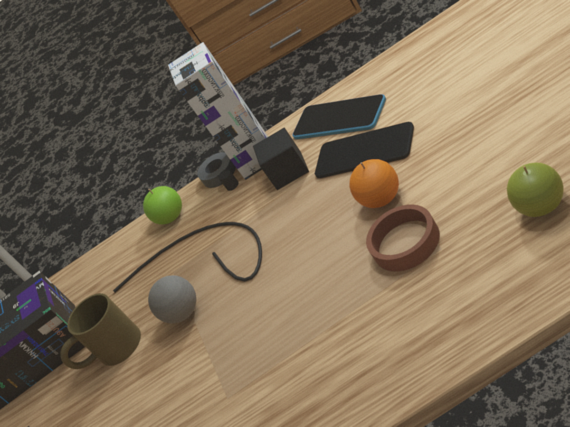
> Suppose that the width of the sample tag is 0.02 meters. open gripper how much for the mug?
roughly 0.11 meters
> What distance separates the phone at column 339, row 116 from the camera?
roughly 1.43 meters
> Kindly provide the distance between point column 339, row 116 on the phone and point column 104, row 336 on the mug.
roughly 0.49 meters
